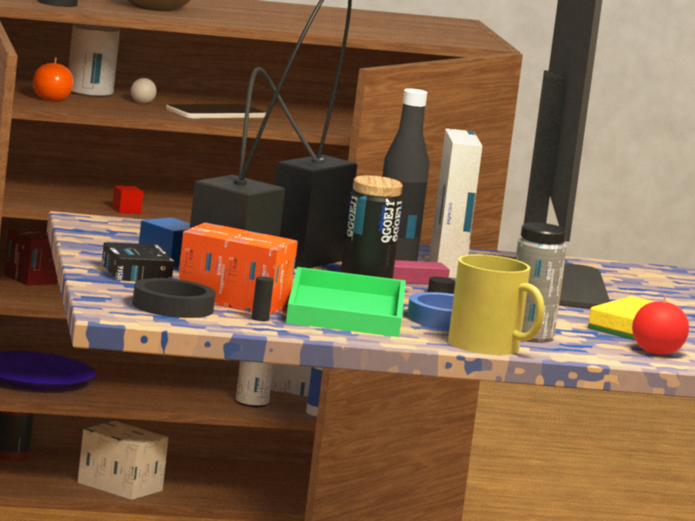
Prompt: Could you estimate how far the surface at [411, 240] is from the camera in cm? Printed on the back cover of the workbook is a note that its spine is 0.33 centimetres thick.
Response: Around 467 centimetres.

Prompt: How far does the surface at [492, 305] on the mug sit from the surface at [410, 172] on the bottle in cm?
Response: It comes to 44 centimetres.

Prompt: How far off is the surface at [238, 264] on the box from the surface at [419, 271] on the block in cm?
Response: Roughly 34 centimetres in a straight line.

